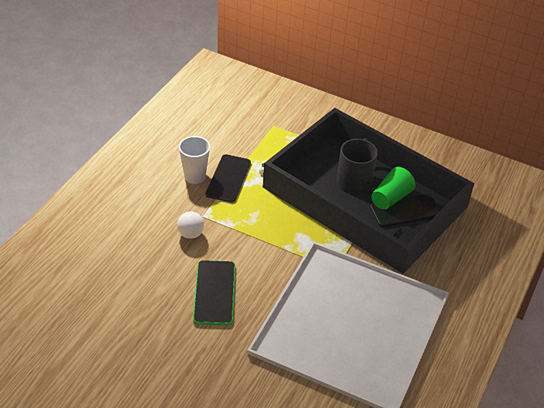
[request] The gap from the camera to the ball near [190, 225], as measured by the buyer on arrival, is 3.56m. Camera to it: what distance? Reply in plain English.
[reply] 3.56m from the camera.
